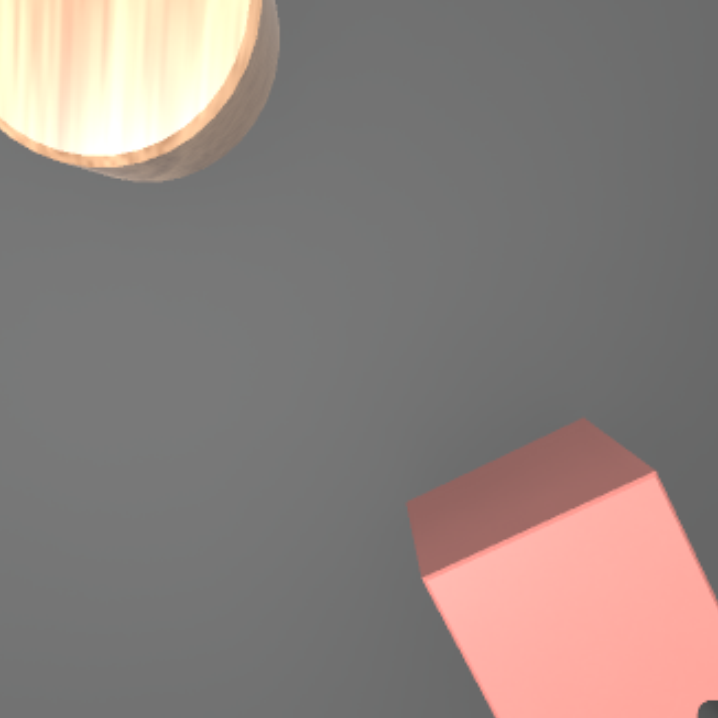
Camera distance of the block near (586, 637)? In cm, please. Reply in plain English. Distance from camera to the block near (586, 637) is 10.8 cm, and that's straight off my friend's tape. 10.8 cm from the camera.
